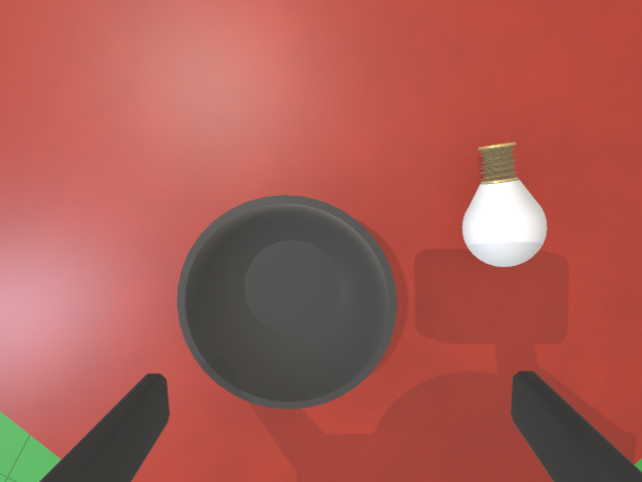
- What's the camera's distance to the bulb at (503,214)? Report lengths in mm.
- About 160 mm.
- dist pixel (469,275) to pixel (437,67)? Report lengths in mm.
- About 87 mm, straight-line.
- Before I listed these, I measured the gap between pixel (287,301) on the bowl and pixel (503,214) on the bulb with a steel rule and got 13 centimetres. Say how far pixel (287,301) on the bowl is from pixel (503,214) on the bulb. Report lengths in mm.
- 130 mm
